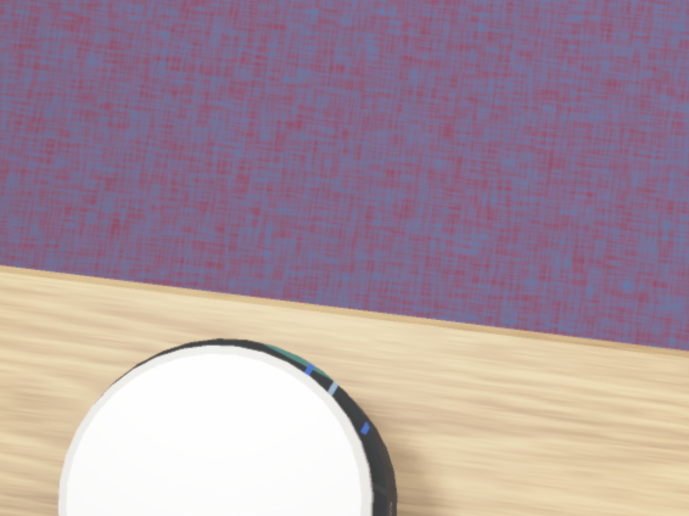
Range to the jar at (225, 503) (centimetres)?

45cm

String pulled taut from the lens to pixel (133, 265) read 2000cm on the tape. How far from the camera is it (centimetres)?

Roughly 119cm. The 2000cm figure must have the wrong number or unit.

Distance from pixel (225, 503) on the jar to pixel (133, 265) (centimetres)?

75cm

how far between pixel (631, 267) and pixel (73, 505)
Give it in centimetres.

76cm

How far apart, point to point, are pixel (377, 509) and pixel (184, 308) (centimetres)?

13cm

